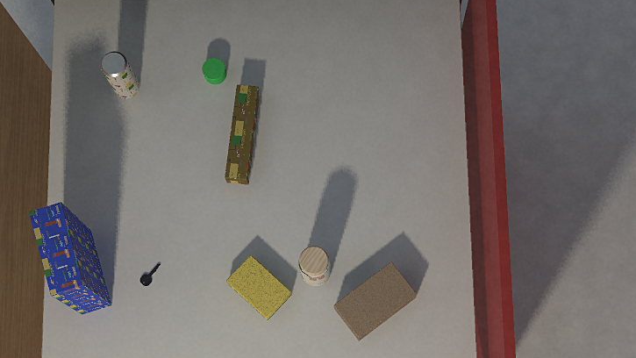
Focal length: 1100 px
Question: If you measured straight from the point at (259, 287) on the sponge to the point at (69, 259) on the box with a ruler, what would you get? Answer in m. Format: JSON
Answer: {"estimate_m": 0.38}

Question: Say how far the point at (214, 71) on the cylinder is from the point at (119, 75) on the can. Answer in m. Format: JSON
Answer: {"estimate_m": 0.2}

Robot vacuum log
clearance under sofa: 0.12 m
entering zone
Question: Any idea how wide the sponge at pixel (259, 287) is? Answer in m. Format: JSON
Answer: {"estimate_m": 0.07}

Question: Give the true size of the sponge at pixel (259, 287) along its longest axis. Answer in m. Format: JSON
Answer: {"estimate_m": 0.12}

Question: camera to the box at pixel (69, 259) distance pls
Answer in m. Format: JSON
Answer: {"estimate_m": 1.96}

